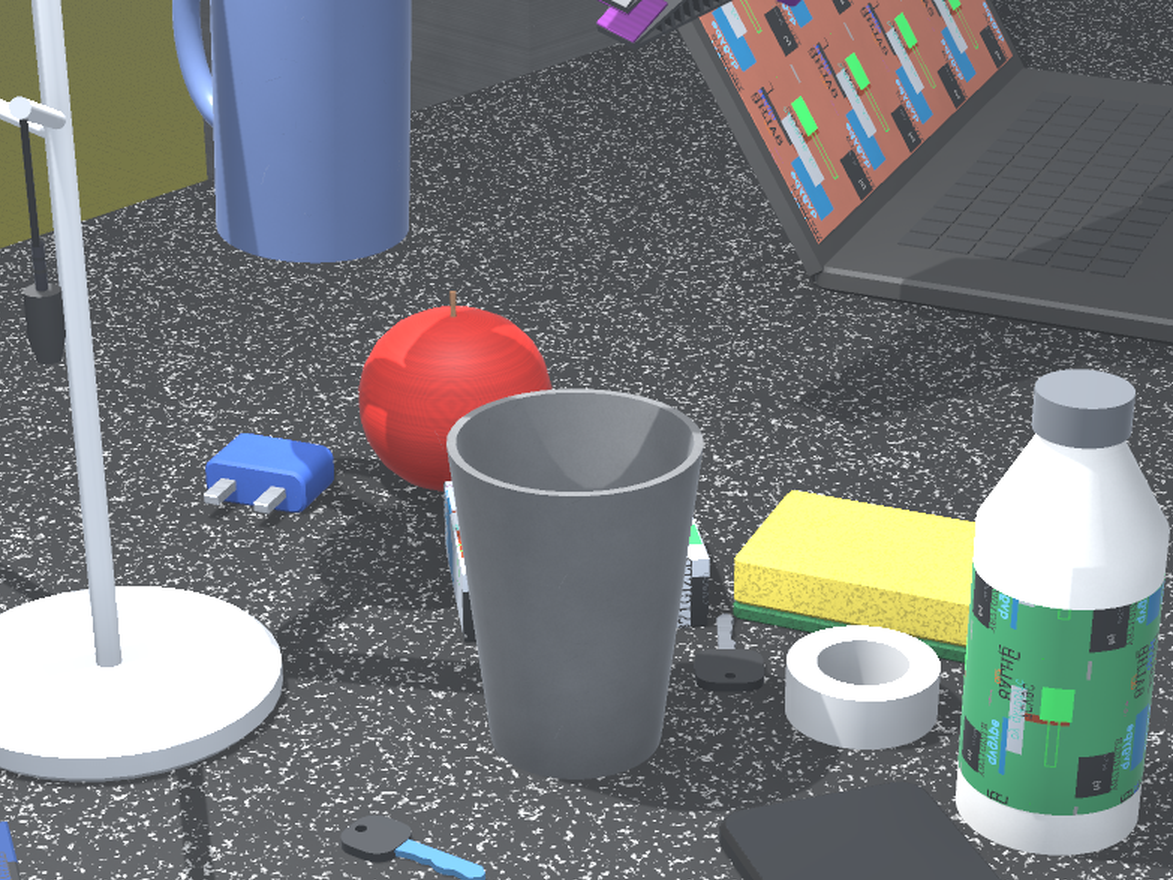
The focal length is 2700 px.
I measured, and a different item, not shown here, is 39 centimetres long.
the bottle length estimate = 15.5 centimetres
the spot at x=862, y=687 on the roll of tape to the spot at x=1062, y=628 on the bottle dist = 11 centimetres
